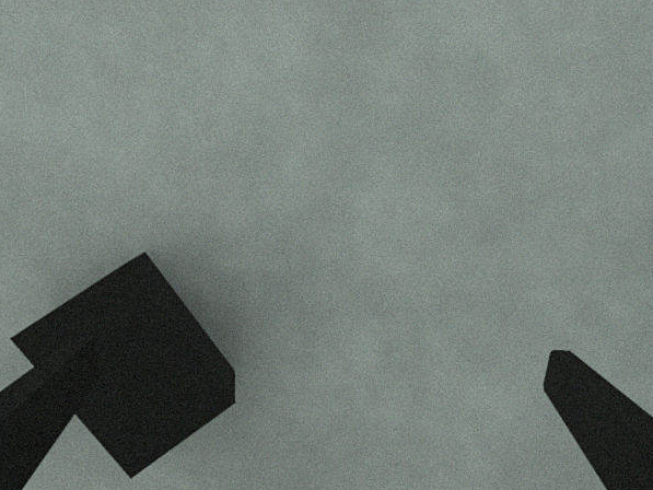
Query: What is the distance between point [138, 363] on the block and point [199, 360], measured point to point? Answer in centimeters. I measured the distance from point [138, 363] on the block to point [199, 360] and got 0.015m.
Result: 1.5
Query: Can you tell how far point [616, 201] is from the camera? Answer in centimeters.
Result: 17
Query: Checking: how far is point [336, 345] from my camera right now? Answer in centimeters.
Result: 15.3
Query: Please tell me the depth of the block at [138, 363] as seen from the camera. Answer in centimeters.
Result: 11.7
